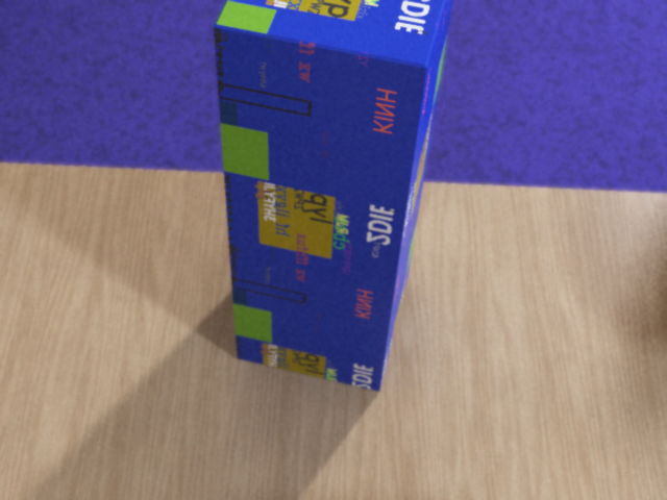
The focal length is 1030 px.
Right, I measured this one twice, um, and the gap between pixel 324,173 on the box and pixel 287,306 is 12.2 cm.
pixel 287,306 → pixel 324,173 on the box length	12.2 cm
